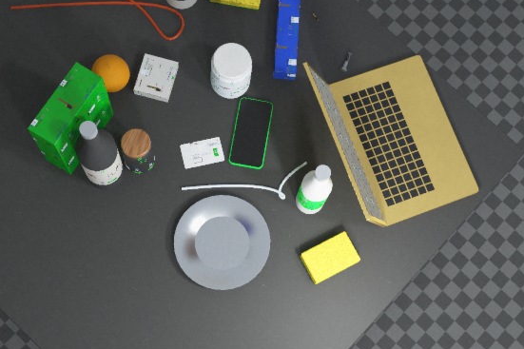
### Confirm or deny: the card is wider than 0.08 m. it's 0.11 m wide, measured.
Yep

